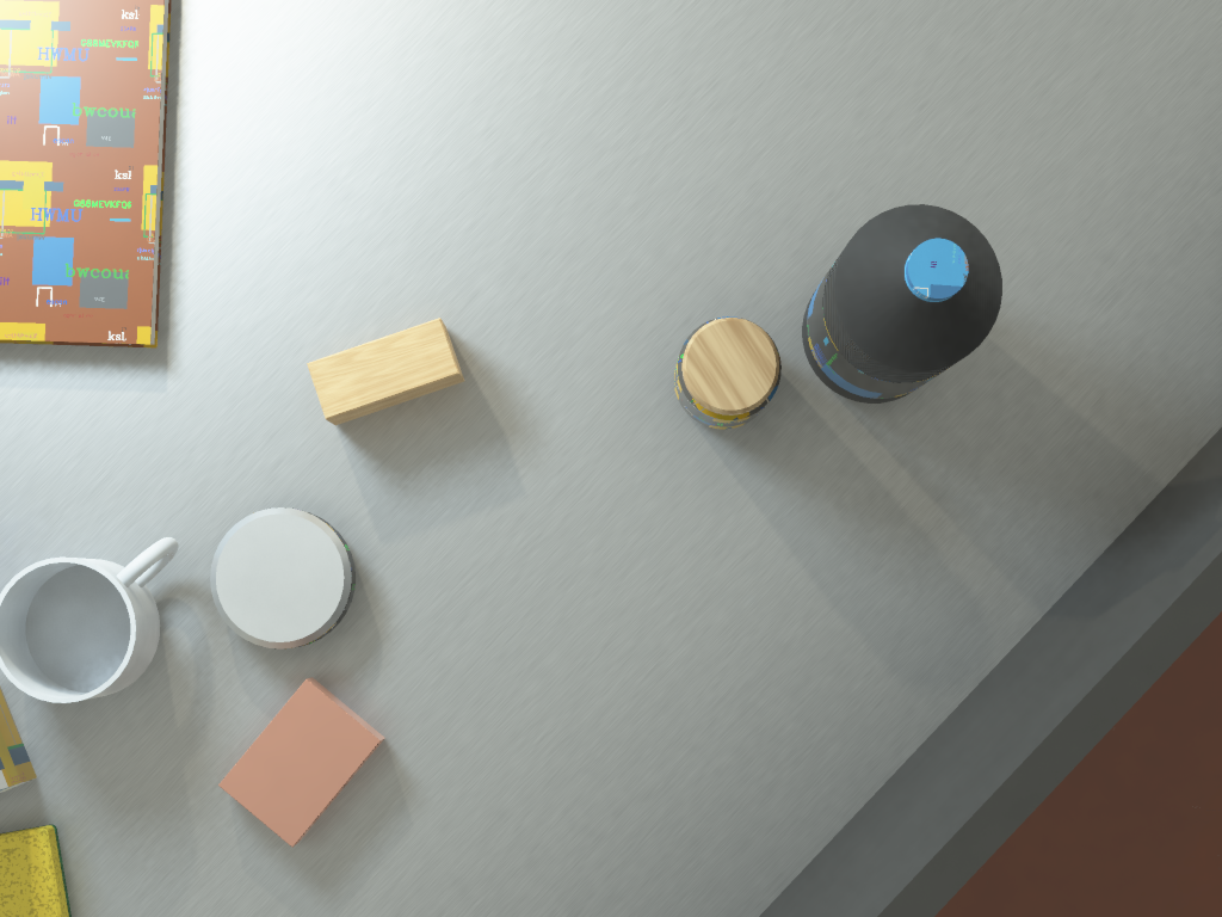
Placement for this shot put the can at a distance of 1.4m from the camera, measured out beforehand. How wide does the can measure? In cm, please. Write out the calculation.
Depth ≈ 140.0 cm (from the question)
Endpoints: (210, 578), (355, 578)
Size in pixels = 355 − 210 = 145 px
Focal length ≈ 2550 px
Physical size = depth × size in pixels / focal length = 140.0 × 145 / 2550 = 8.0 cm
